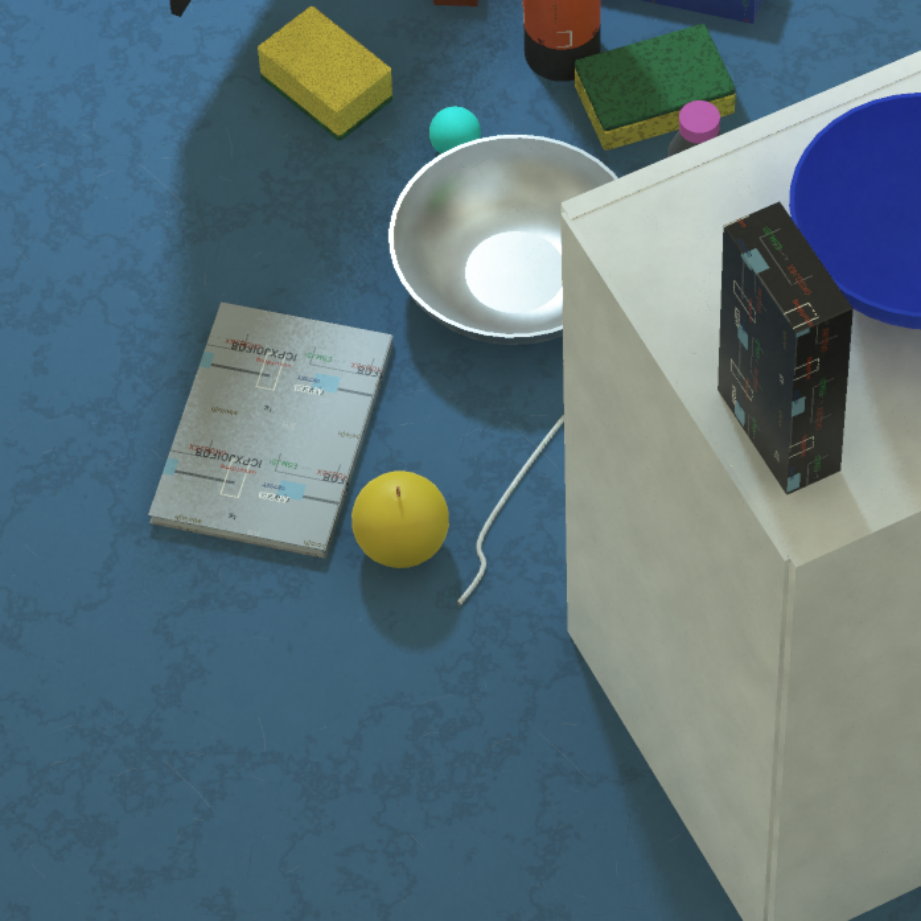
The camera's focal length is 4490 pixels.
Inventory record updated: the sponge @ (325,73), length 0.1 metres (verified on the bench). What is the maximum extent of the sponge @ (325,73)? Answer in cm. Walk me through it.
True span = 10.0 cm (given)
There's nothing to calculate: the length is 10.0 cm.
